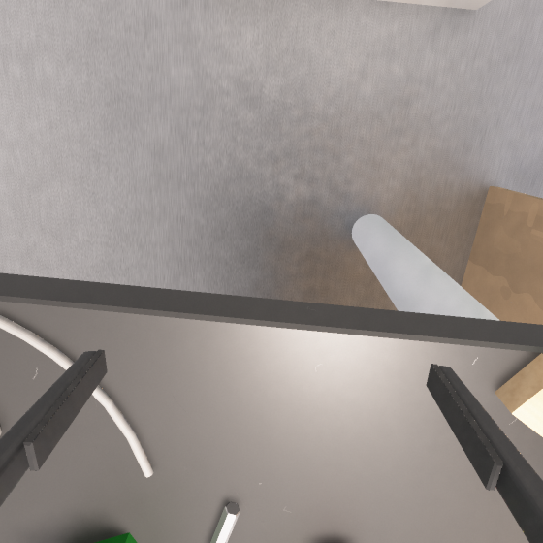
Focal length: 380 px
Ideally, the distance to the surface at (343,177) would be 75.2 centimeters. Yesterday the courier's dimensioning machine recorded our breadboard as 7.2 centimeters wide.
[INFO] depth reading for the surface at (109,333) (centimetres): 18.5
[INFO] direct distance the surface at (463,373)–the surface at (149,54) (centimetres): 89.1
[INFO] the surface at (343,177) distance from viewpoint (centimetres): 89.6
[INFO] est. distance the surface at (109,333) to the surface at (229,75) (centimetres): 79
